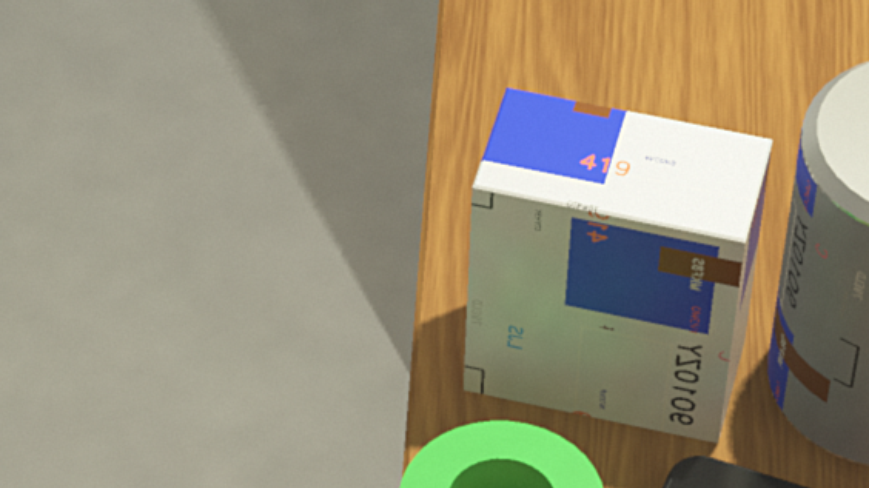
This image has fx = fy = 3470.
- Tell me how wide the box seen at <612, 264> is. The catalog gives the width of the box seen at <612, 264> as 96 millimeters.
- 96 millimeters
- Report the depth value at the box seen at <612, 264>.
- 1110 millimeters
